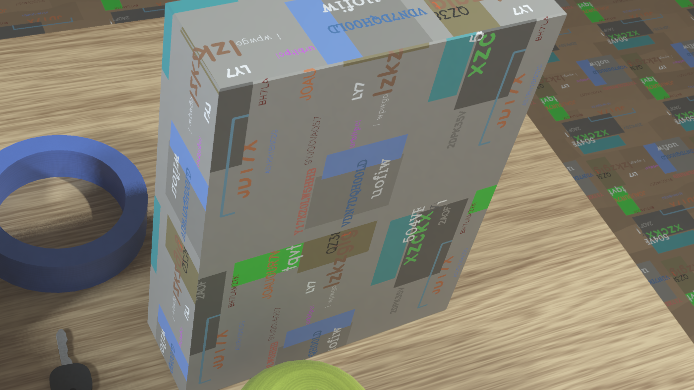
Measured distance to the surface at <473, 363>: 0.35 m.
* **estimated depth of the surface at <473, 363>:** 0.35 m
